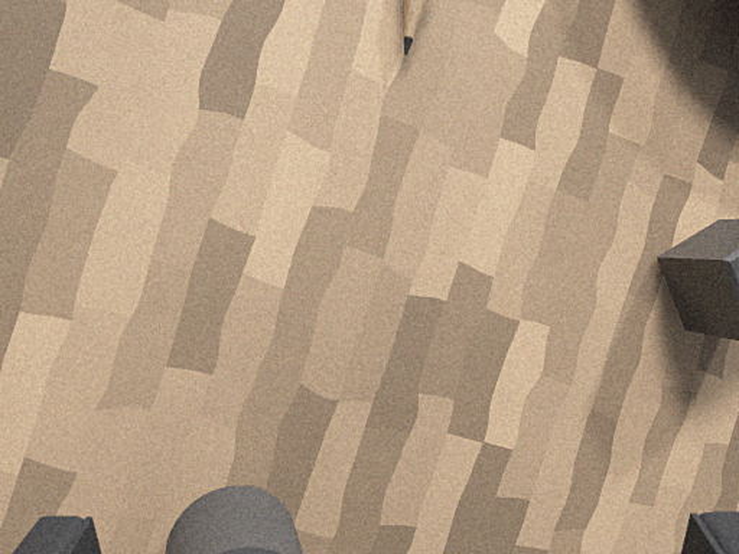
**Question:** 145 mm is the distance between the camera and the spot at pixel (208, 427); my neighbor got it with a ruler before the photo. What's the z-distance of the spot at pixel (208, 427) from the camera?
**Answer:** 145 mm

